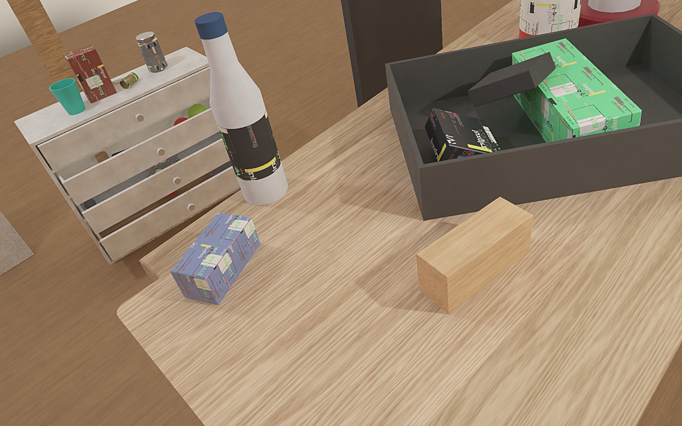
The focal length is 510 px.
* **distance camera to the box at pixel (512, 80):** 62 cm
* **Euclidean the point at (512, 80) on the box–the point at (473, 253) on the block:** 27 cm
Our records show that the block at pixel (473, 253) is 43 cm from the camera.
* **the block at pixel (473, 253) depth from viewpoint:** 43 cm
